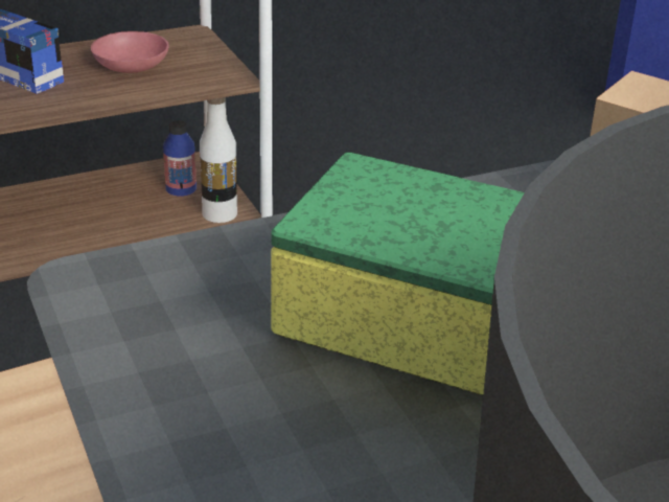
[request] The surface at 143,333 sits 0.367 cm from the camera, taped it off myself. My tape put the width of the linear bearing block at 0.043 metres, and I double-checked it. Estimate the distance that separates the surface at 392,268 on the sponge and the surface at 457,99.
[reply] 2.081 metres
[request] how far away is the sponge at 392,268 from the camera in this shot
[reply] 0.333 metres
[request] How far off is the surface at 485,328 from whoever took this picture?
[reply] 0.33 metres
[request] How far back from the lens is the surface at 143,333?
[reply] Roughly 0.367 metres. The 0.367 cm figure must have the wrong number or unit.
